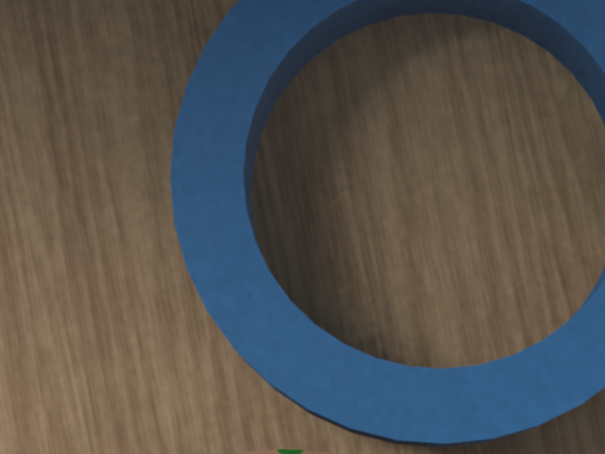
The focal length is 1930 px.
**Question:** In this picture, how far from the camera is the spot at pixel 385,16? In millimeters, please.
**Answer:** 400 millimeters

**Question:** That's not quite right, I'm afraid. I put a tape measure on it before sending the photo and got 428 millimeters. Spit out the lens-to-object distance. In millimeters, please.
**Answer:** 428 millimeters

